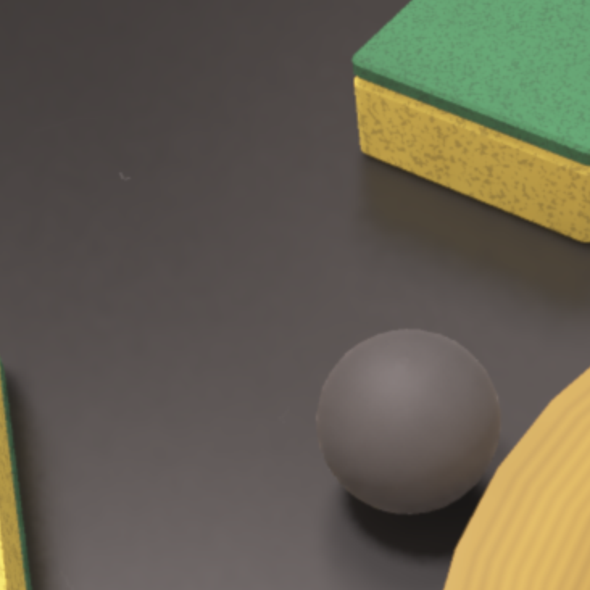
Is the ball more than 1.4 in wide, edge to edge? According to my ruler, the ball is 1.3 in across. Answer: Nope
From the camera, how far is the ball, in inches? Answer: 10.2 in
